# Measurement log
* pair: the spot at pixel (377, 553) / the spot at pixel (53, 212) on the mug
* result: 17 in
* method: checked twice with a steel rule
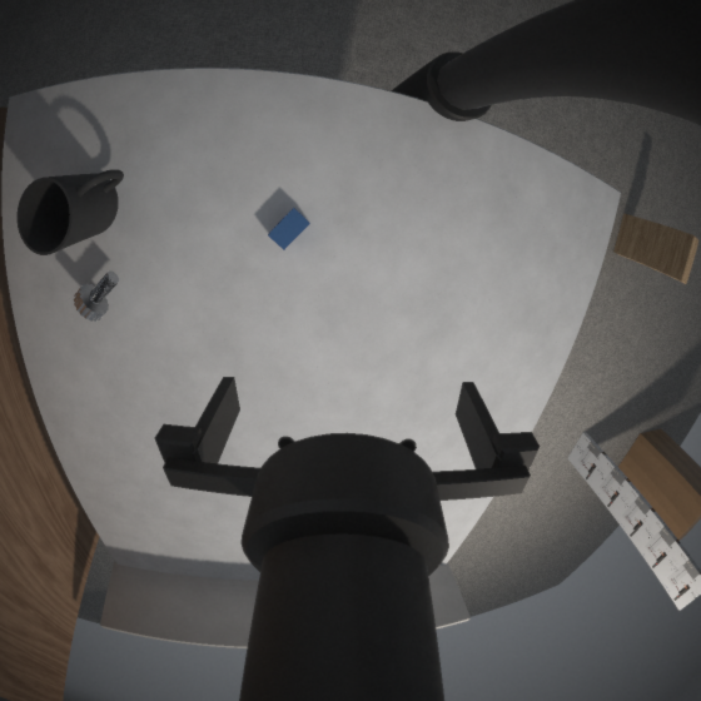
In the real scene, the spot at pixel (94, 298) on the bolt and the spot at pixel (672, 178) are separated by 90 in, point to point.
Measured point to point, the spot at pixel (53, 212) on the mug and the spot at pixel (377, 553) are 17 in apart.
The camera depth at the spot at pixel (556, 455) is 72 in.
